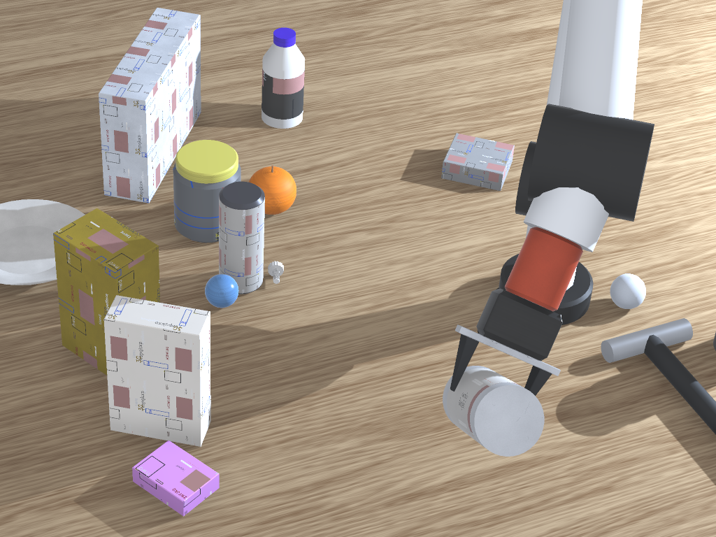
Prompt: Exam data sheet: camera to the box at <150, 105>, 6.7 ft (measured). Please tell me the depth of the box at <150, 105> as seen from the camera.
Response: The answer is 6.7 ft.

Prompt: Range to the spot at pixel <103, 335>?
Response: It's 6 ft away.

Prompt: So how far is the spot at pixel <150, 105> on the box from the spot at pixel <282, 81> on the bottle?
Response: Straight line: 0.8 ft.

